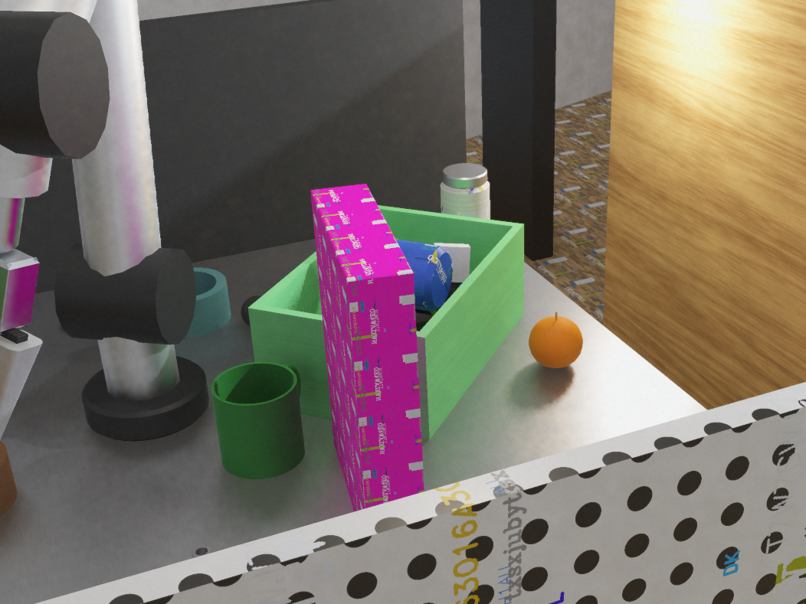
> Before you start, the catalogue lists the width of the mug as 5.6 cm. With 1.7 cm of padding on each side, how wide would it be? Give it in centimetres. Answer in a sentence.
That comes to 9 cm.
